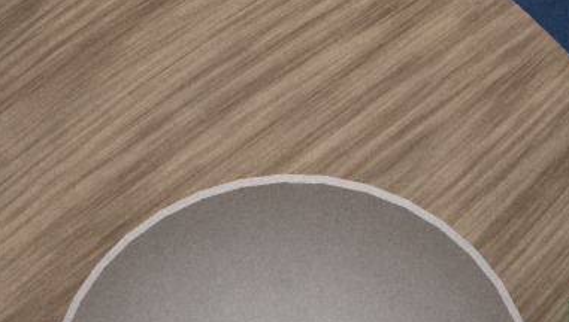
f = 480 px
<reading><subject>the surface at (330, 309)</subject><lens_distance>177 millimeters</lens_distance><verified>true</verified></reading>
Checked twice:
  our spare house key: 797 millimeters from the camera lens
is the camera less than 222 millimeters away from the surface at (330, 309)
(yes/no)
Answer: Yes
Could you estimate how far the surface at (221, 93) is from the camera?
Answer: The camera is separated from the surface at (221, 93) by 218 millimeters.
